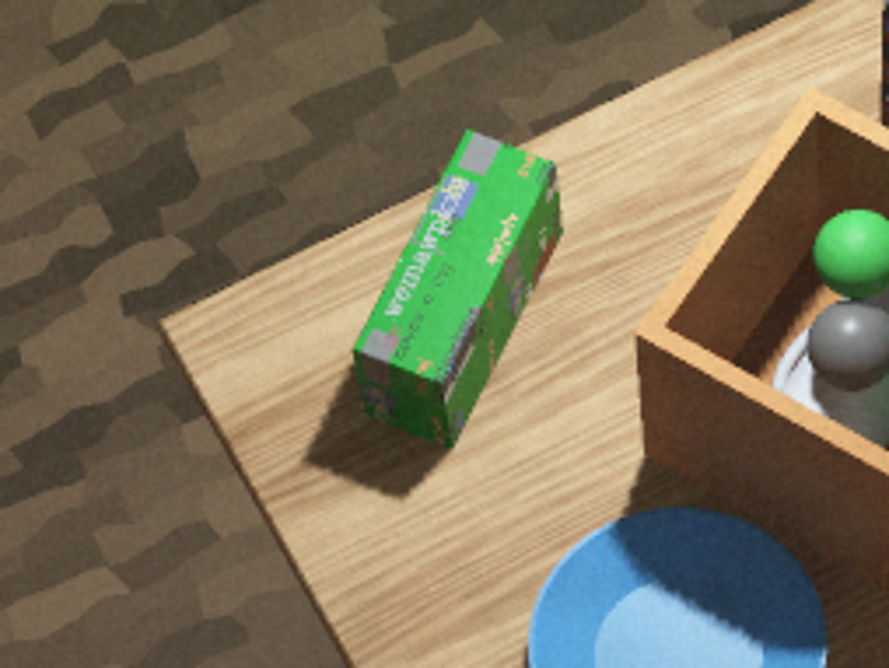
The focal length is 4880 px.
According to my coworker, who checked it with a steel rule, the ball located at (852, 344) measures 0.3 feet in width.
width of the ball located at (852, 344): 0.3 feet
